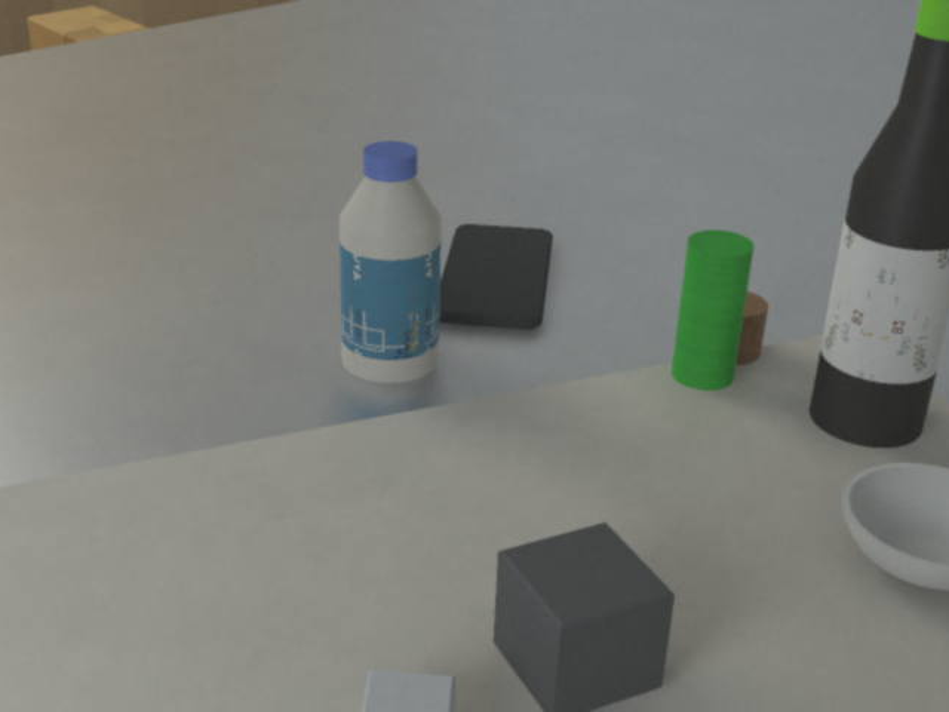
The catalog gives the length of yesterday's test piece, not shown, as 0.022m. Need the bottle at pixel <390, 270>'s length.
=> 0.138m
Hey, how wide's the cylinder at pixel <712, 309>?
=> 0.035m
